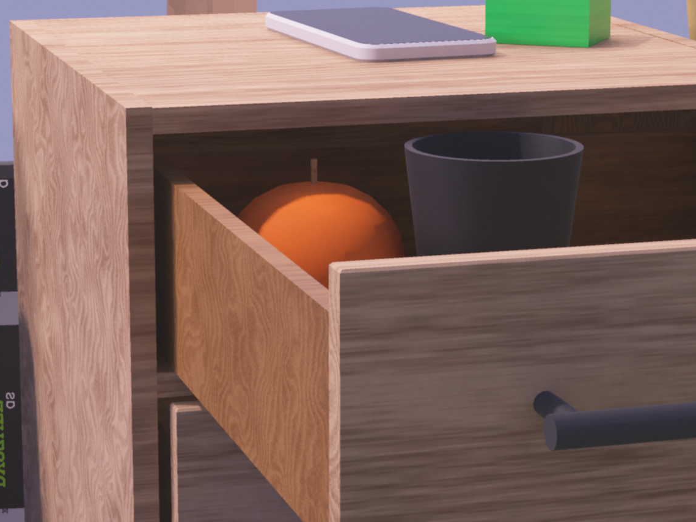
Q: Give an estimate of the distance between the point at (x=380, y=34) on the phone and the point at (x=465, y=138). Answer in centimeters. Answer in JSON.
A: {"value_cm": 13.2}
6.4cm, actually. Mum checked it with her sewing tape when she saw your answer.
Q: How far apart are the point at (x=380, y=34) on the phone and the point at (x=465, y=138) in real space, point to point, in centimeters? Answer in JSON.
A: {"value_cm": 6.4}
